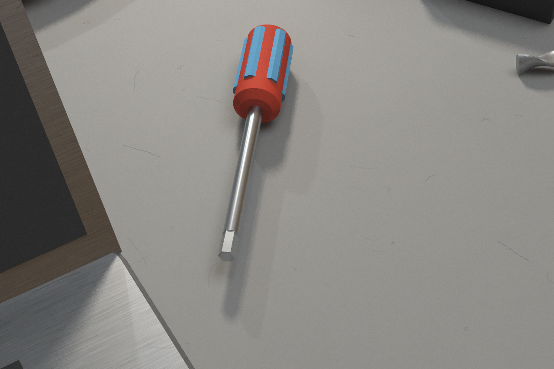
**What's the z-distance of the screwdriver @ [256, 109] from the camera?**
About 39.4 centimeters

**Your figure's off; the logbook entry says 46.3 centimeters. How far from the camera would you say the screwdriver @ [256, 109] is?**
46.3 centimeters

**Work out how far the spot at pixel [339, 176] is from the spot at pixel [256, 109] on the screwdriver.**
About 5 centimeters

